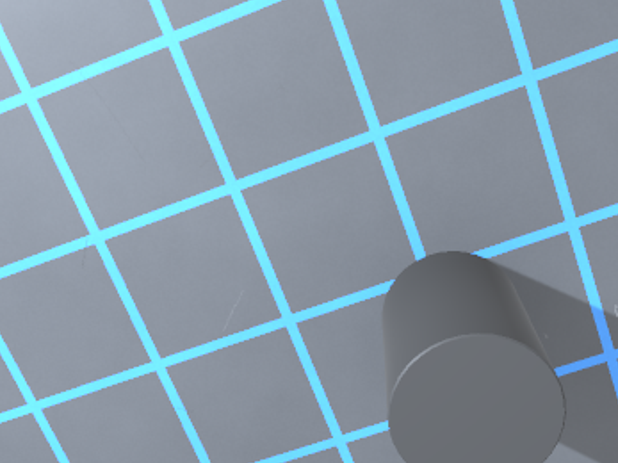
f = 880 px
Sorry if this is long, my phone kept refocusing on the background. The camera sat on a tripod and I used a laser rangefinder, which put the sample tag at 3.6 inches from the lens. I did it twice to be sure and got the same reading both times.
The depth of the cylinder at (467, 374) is 6.9 inches.
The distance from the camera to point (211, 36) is 8.5 inches.
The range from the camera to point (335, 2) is 8.3 inches.
